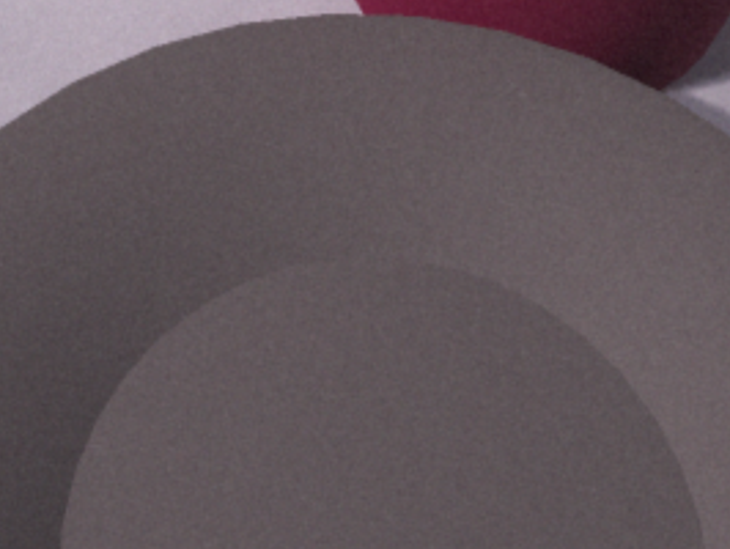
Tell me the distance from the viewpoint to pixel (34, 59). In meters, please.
roughly 0.185 metres
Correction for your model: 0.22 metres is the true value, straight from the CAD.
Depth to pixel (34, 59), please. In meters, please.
0.22 metres
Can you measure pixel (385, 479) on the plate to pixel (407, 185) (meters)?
roughly 0.05 metres
